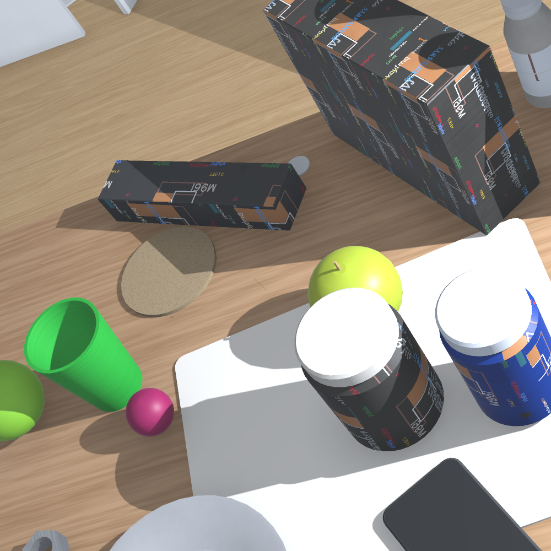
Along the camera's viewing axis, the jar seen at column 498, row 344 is 28 inches out.
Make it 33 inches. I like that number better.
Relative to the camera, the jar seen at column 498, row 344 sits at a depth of 28 inches.
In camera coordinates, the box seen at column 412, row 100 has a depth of 31 inches.
